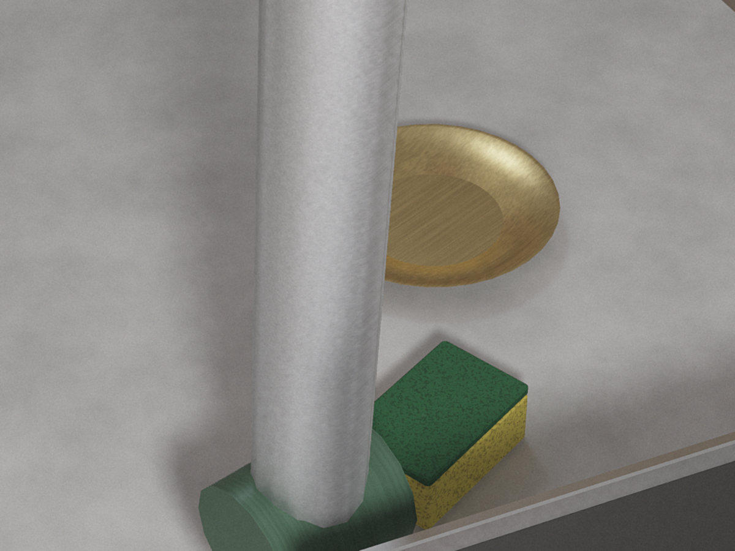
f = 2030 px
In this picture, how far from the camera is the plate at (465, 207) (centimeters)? approx. 126.9 cm
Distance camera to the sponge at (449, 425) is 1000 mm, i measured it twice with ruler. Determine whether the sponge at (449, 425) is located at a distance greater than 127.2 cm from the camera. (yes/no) no
